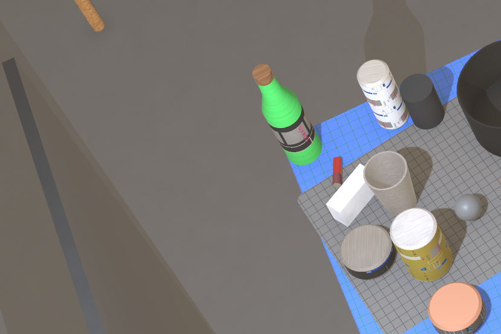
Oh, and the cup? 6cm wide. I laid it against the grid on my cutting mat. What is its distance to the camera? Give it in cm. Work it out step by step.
Actual size ≈ 6.0 cm (as stated)
Endpoints: (372, 191), (409, 174)
Size in pixels = sqrt((409 - 372)^2 + (191 - 174)^2) = 41 px
Focal length ≈ 2170 px
Distance = focal length * actual size / size in pixels = 2170 * 6.0 / 41 = 317.6 cm
